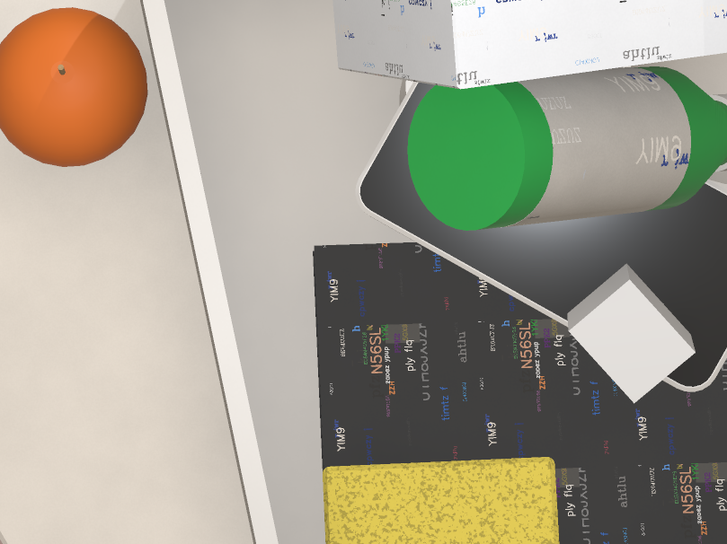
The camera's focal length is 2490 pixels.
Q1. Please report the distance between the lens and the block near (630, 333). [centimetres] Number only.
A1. 92.7

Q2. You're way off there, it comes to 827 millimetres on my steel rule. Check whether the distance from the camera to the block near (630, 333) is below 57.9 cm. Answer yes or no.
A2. no

